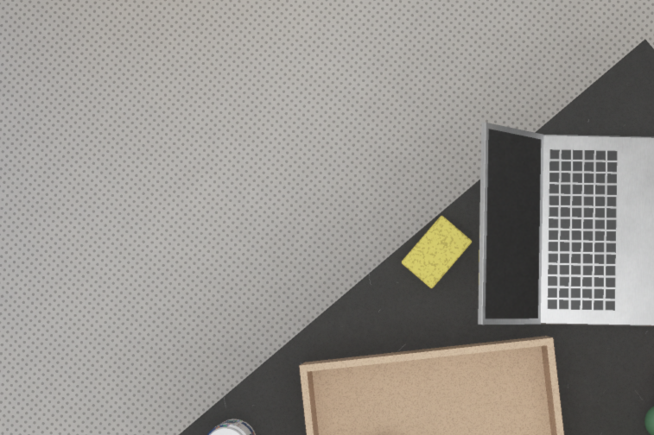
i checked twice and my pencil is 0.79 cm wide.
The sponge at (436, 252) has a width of 6 cm.
